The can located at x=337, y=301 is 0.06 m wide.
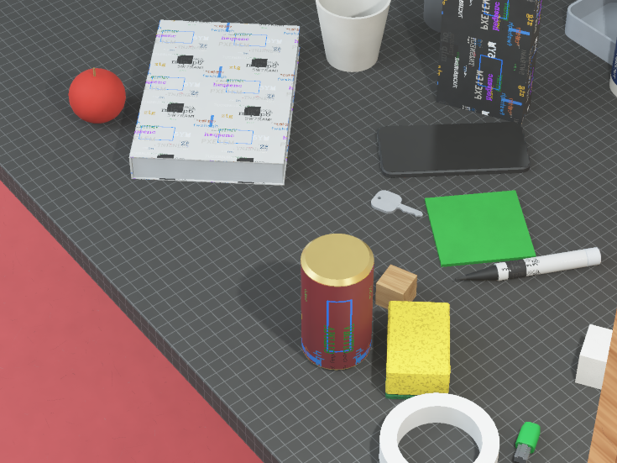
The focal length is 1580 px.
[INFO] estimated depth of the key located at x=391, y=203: 1.54 m.
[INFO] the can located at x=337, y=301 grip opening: 0.06 m.
